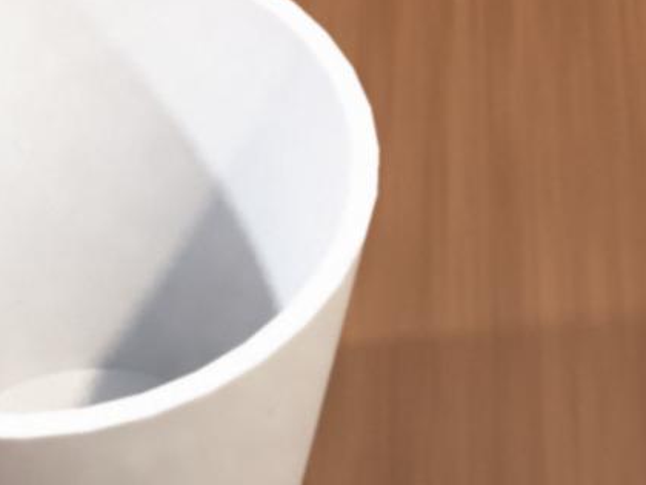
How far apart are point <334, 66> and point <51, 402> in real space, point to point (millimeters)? As the crow flies, point <334, 66> to point <51, 402> is 87 mm.
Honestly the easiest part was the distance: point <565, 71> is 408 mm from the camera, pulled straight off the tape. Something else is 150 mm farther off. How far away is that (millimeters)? Going by the figure you gave, it's 558 mm.
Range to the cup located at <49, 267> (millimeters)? Along the camera's viewing axis, the cup located at <49, 267> is 346 mm out.
